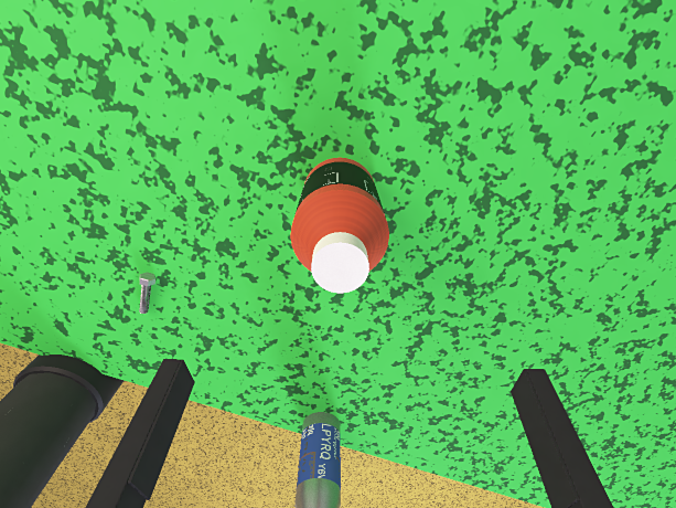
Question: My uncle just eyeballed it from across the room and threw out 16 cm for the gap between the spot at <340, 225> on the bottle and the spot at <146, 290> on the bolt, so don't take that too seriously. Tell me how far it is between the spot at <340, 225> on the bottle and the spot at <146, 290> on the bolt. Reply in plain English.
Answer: Straight line: 22.9 cm.

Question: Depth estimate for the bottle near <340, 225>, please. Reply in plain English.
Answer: Maybe 19.2 cm.

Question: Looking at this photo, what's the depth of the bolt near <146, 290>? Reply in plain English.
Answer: It's about 32.7 cm away.

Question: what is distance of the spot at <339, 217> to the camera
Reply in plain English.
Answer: Close to 19.5 cm.

